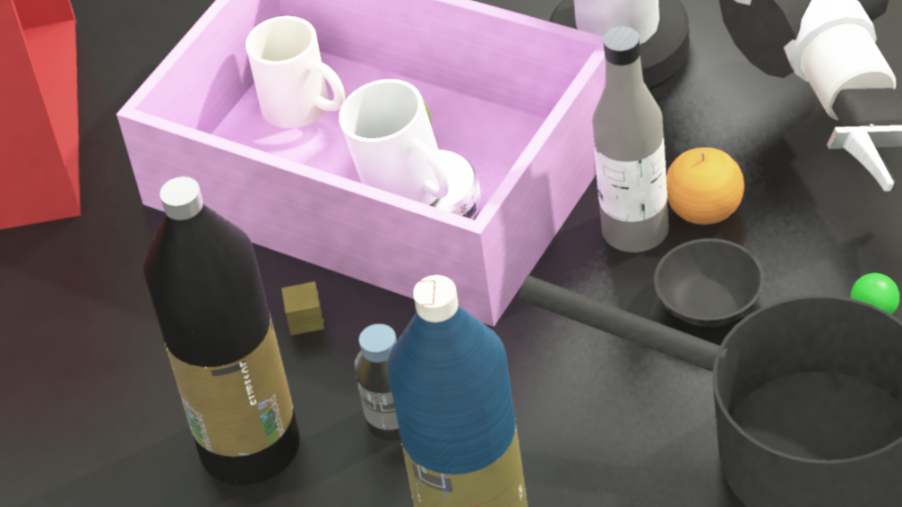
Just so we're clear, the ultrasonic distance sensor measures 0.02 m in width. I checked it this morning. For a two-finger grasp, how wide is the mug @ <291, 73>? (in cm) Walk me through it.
Distance: about 214.2 cm
Opposite edges: (256, 87), (319, 57)
Size in the image = sqrt((319 - 256)^2 + (87 - 57)^2) = 70 px
Focal length: about 2240 px
Real size = distance * size in the image / focal length = 214.2 * 70 / 2240 = 6.7 cm
